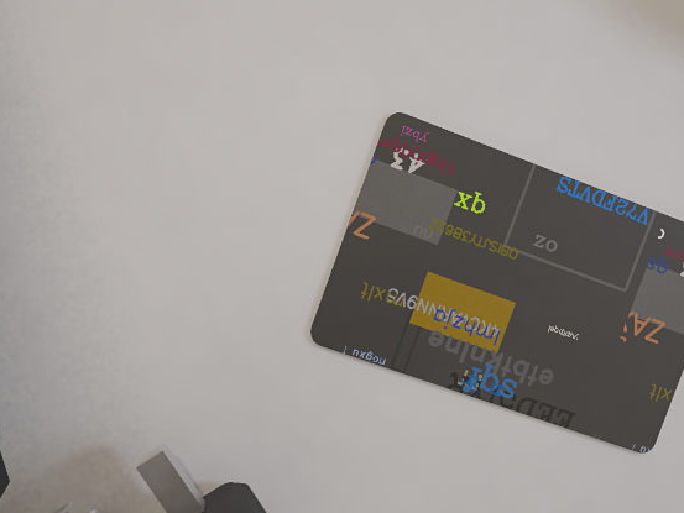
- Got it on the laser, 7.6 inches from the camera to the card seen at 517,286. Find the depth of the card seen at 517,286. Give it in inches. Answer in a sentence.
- In camera coordinates, the card seen at 517,286 has a depth of 7.6 inches.
